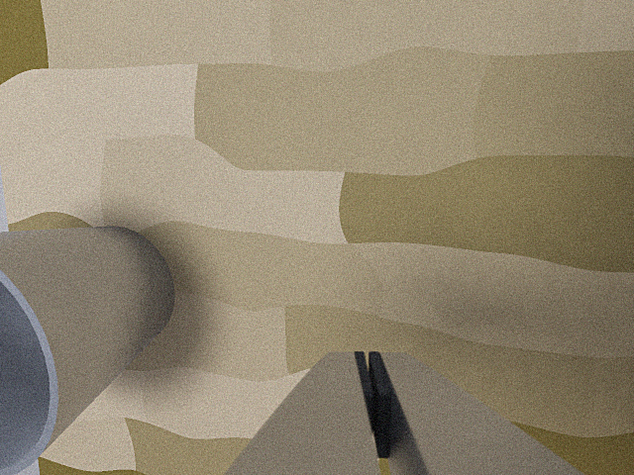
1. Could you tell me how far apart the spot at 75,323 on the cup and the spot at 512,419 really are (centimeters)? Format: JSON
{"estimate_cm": 16}
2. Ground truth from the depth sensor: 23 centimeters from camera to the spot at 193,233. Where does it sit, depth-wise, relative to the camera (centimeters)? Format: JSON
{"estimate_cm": 23}
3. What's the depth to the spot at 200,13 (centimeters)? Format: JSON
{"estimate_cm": 21}
